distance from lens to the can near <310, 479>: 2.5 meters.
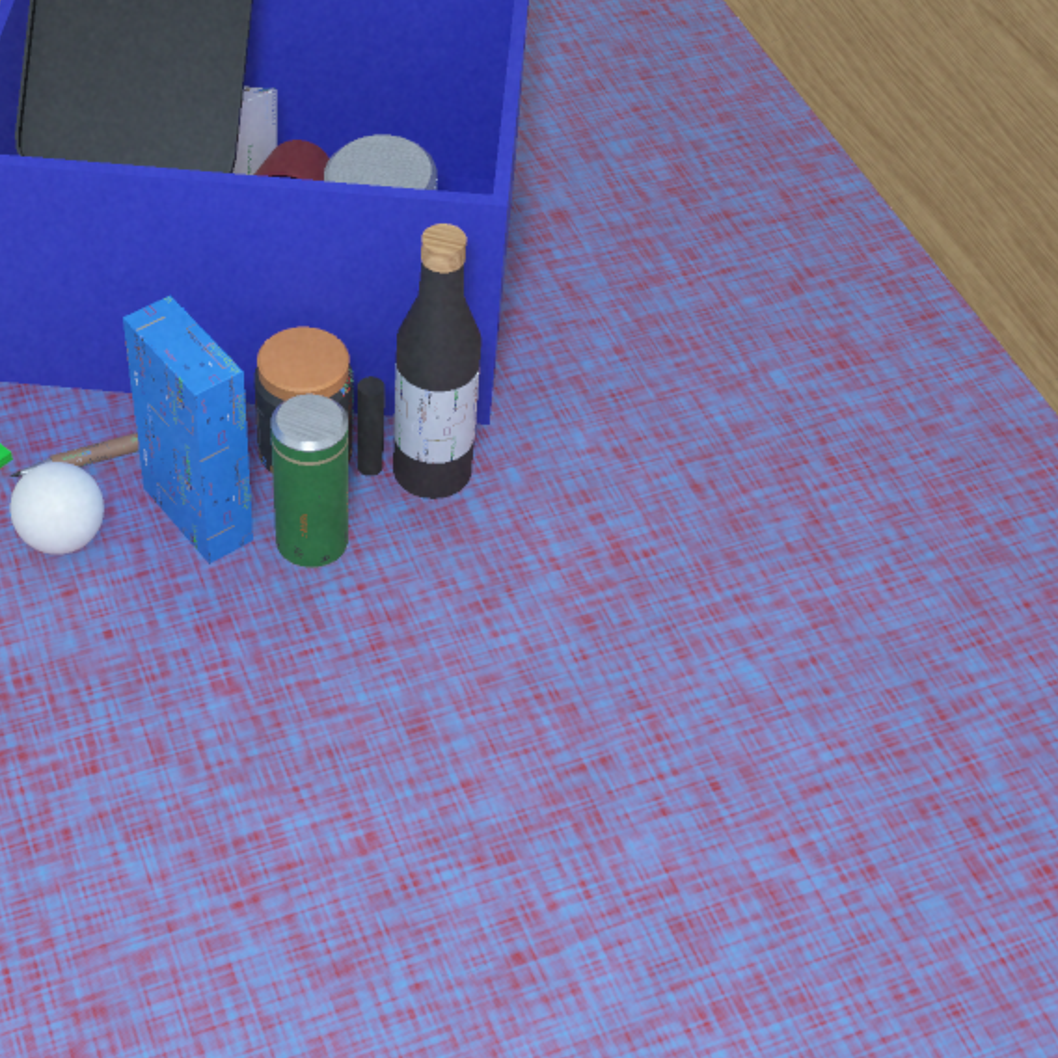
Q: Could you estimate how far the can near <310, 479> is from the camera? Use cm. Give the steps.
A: Depth ≈ 250.0 cm, as given
So the depth is 250.0 cm.
